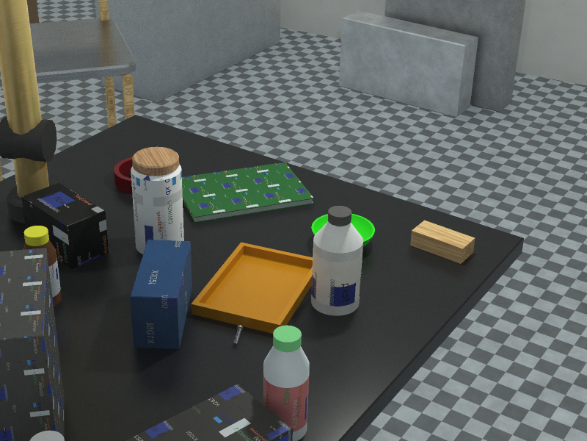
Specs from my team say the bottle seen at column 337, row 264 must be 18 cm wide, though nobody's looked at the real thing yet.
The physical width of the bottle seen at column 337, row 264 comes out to 6 cm.
